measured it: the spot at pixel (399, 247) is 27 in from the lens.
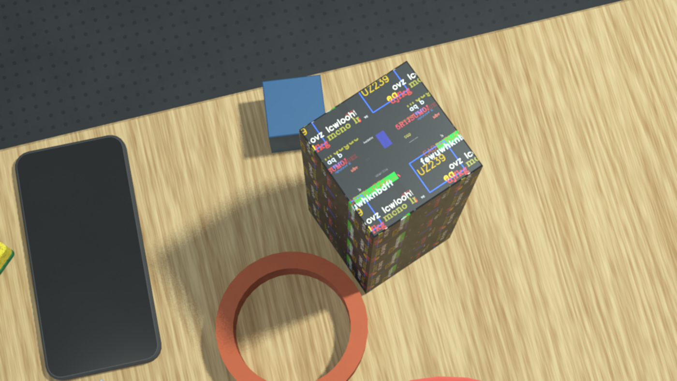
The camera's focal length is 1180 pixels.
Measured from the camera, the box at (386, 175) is 23.8 in away.
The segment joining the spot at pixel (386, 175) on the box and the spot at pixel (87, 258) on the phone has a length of 10.4 in.
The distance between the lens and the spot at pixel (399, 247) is 27 in.
